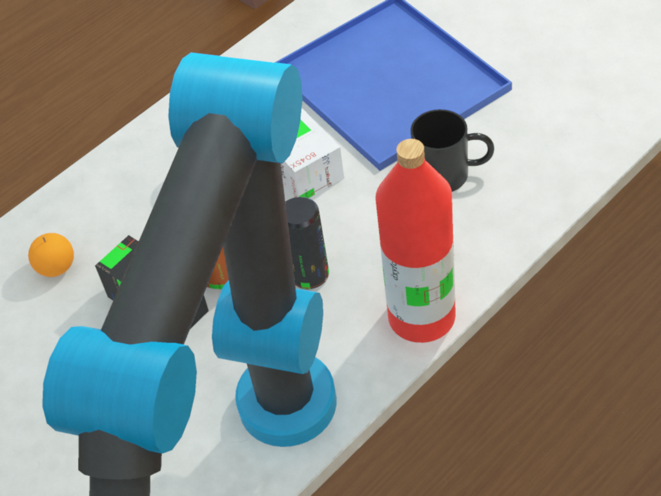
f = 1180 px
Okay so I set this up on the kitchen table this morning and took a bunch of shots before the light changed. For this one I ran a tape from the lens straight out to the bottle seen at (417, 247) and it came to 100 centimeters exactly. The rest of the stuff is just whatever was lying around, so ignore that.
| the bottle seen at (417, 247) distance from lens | 100 centimeters |
